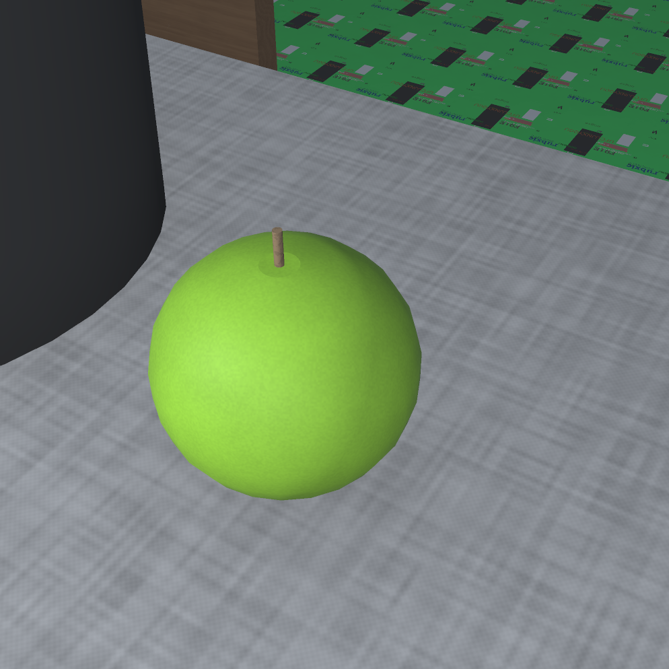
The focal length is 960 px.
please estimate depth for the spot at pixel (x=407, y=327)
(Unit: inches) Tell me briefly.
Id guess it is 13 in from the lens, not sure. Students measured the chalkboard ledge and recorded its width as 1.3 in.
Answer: Estimated at 9.5 in.
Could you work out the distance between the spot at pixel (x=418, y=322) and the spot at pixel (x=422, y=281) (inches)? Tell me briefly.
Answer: Estimated: 0.9 in.
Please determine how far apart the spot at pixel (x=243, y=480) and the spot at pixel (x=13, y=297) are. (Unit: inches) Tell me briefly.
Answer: 4.2 in or so.
